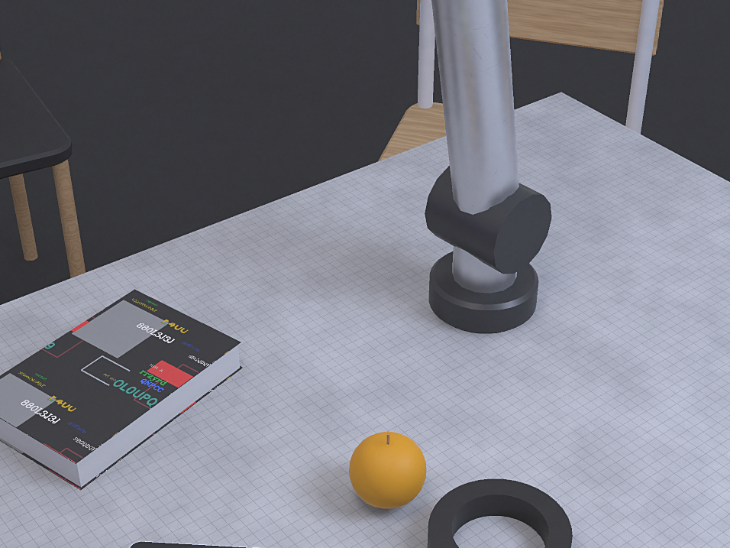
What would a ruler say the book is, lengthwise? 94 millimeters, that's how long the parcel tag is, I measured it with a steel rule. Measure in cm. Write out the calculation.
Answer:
Depth ≈ 113.6 cm
Edge pixels: (15, 449), (191, 317)
Size in pixels = sqrt((191 - 15)^2 + (449 - 317)^2) = 220 px
Focal length ≈ 1280 px
Physical size = depth * size in pixels / focal length = 113.6 * 220 / 1280 = 19.5 cm
